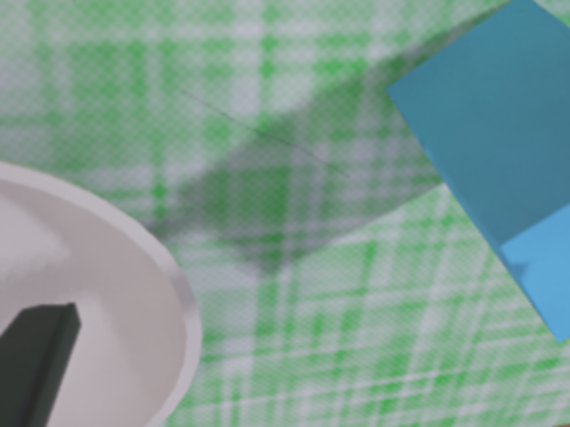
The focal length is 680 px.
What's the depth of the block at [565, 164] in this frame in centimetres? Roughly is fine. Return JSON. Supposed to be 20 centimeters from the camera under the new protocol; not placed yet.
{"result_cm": 10}
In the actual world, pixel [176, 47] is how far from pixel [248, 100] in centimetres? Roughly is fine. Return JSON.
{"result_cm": 2}
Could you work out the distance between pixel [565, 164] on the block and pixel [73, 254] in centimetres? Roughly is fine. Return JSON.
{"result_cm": 9}
